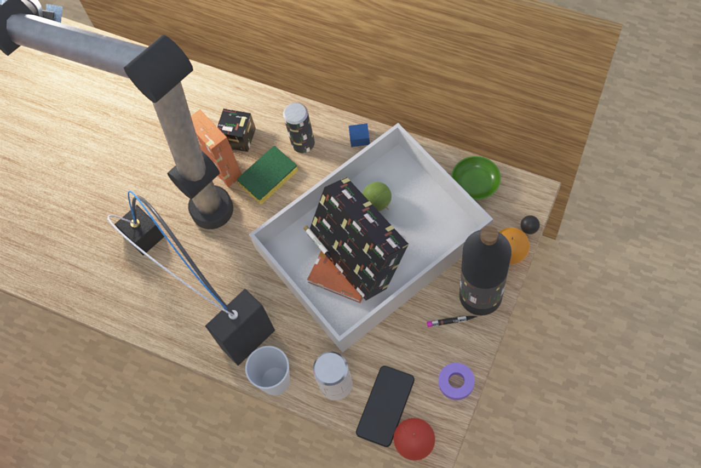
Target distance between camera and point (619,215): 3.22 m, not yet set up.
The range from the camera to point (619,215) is 2.88 m.
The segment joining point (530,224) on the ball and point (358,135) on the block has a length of 0.42 m.
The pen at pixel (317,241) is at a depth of 1.89 m.
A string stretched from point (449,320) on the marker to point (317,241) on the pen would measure 0.32 m.
